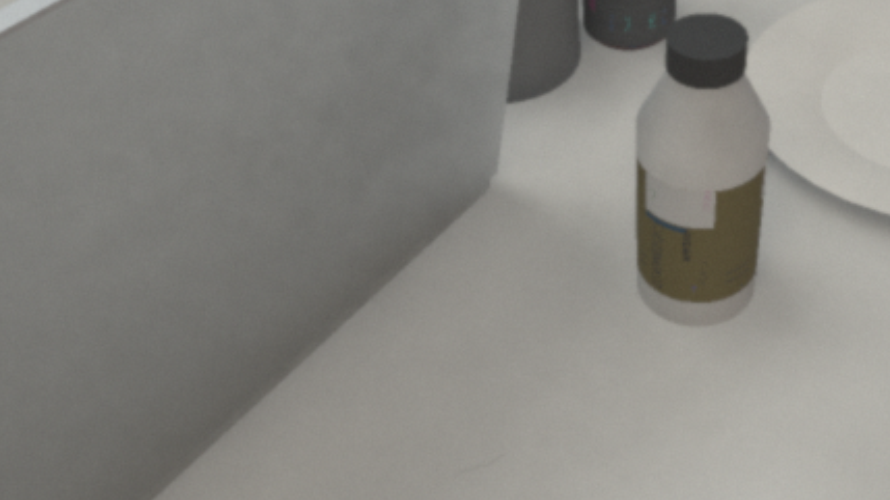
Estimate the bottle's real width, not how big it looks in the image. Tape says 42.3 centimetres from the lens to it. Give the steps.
Distance from the camera = 42.3 cm (as stated)
Edge pixels: (637, 169), (766, 169)
Span in pixels = 766 - 637 = 129 px
Focal length: about 1100 px
Actual span = distance from the camera * span in pixels / focal length = 42.3 * 129 / 1100 = 5.0 cm
